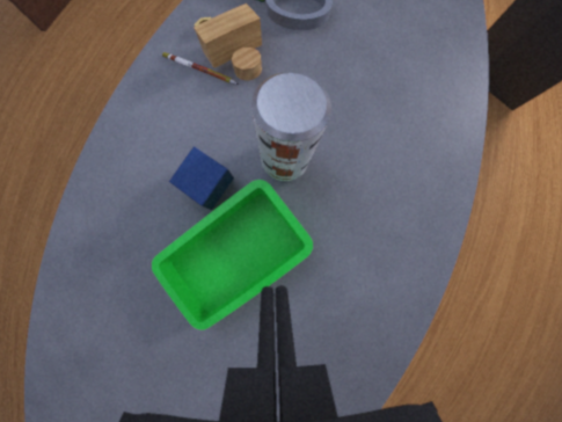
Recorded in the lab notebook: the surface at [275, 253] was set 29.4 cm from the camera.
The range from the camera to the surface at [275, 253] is 29.4 cm.
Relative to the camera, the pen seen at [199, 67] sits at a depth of 30.8 cm.
